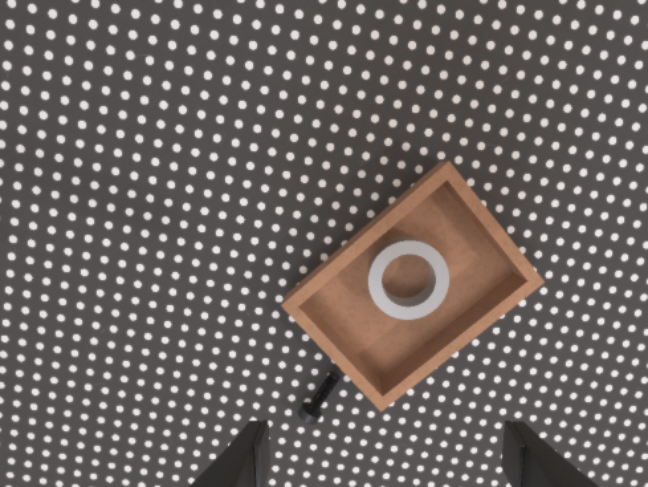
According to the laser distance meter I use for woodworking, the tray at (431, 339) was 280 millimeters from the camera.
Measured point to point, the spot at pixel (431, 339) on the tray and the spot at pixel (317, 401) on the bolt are 84 millimeters apart.
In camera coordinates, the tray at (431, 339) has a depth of 280 millimeters.
